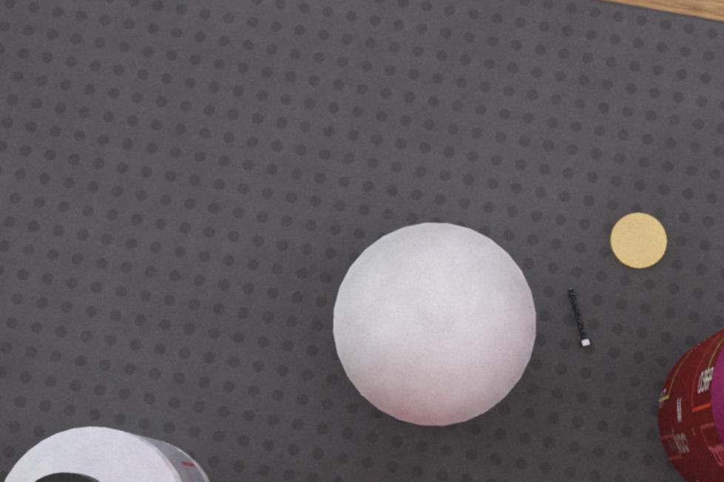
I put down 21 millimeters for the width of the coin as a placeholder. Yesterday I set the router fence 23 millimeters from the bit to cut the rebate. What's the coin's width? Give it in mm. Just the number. 22
